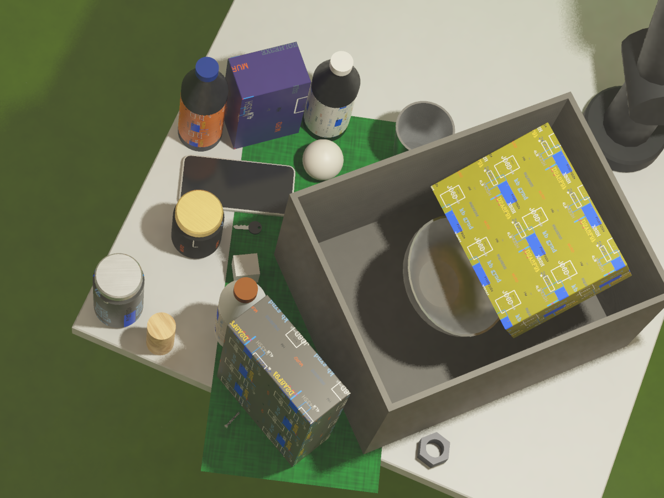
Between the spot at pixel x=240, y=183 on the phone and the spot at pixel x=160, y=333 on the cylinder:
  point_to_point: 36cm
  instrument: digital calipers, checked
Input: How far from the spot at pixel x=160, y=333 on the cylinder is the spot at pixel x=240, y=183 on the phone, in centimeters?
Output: Taking depth into account, the spot at pixel x=240, y=183 on the phone and the spot at pixel x=160, y=333 on the cylinder are 36 cm apart.
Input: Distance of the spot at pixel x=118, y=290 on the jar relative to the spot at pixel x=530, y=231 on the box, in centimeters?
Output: Going straight from the spot at pixel x=530, y=231 on the box to the spot at pixel x=118, y=290 on the jar covers 70 cm.
